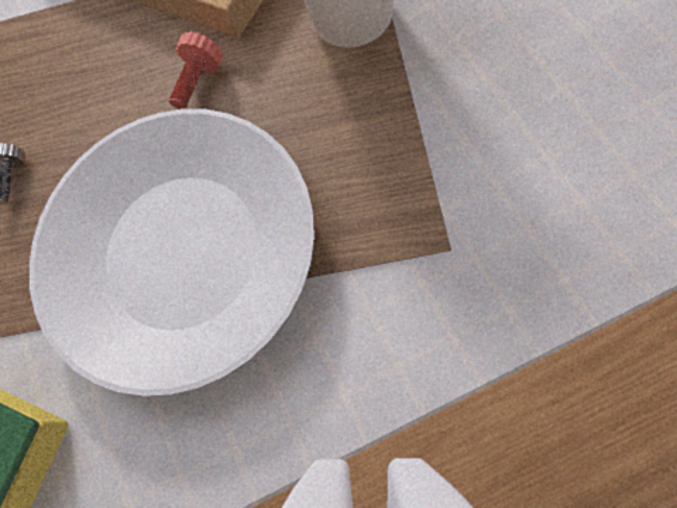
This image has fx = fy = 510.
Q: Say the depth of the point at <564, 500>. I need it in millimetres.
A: 829
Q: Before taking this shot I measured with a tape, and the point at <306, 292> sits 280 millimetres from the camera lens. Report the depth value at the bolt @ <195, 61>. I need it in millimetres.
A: 314
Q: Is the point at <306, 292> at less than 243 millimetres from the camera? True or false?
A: false
